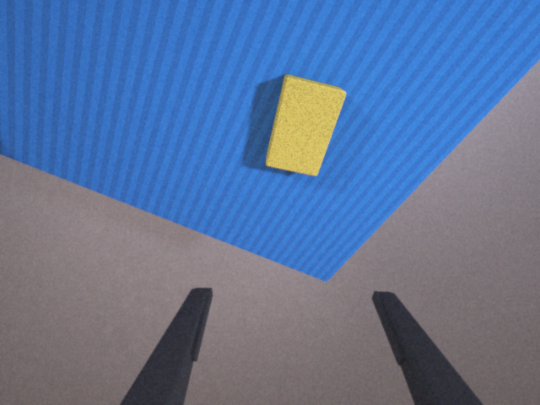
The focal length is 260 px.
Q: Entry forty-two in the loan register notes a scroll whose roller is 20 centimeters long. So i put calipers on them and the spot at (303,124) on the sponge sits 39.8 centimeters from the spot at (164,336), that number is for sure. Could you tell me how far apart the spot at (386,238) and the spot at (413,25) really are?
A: 150.8 centimeters
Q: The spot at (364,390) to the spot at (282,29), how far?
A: 357.4 centimeters
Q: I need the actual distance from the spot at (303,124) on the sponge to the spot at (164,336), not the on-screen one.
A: 39.8 centimeters
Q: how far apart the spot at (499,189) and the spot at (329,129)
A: 163 centimeters
